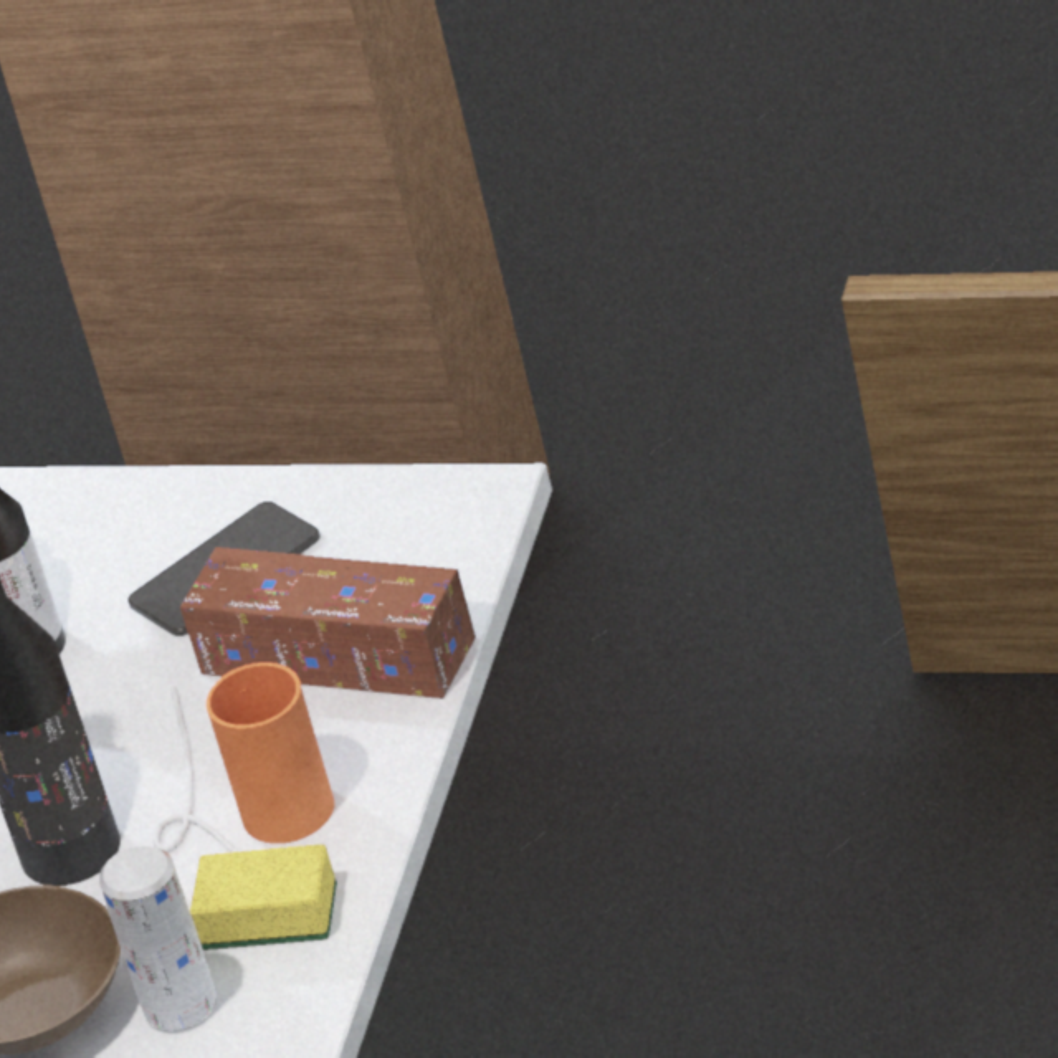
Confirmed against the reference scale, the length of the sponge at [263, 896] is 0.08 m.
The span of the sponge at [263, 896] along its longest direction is 0.08 m.
